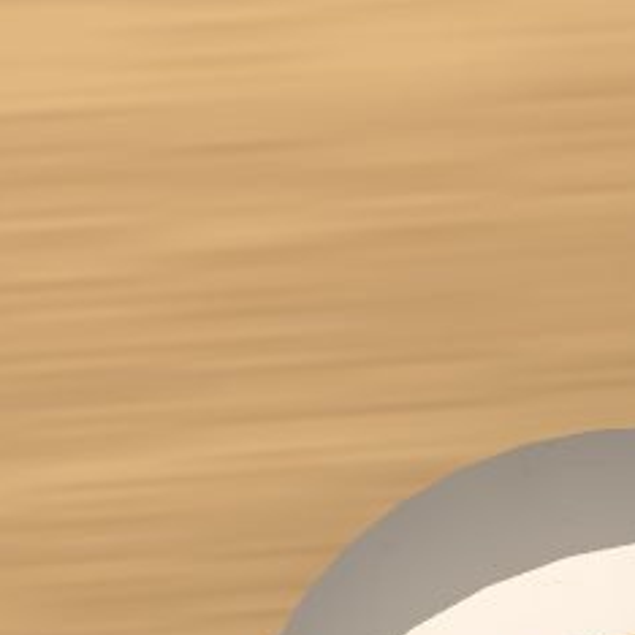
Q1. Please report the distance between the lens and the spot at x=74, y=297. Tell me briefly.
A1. Roughly 0.125 meters.

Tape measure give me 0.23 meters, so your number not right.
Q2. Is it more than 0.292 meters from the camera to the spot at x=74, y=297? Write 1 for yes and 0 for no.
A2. 0

